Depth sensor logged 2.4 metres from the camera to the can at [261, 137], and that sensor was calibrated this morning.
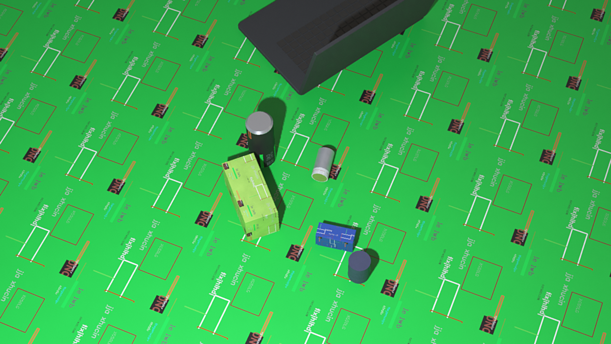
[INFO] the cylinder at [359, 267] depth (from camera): 2.31 metres
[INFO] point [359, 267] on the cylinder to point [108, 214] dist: 0.61 metres
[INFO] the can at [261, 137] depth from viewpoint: 2.4 metres
